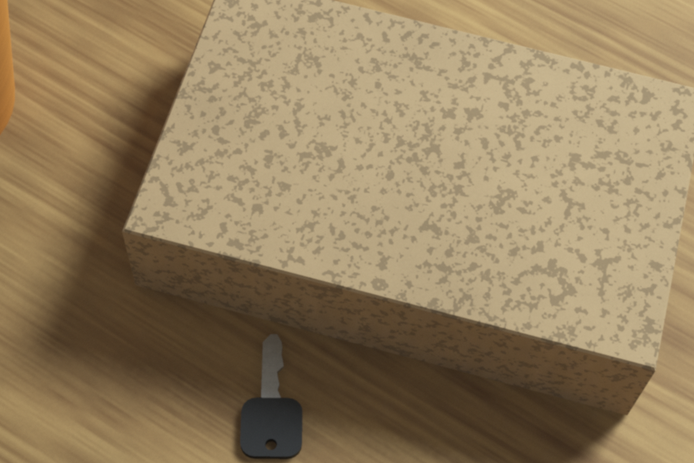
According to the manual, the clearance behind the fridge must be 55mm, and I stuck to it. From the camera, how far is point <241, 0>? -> Maybe 498mm.
